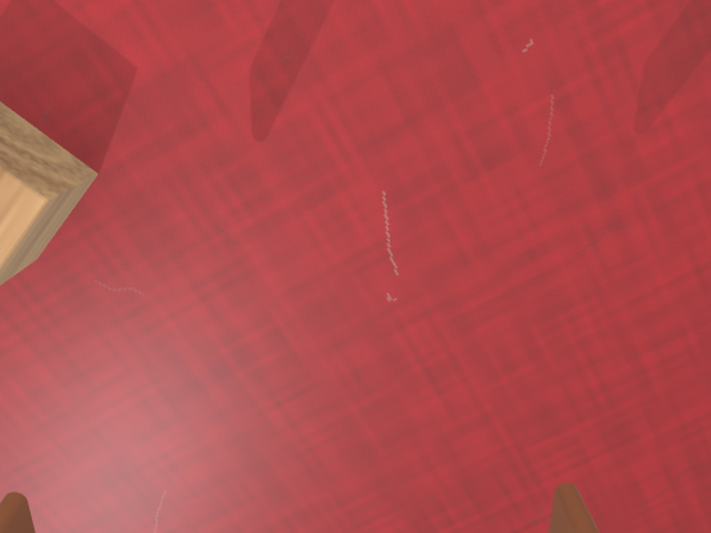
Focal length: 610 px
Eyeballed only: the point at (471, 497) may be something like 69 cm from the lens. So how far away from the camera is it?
22.8 cm
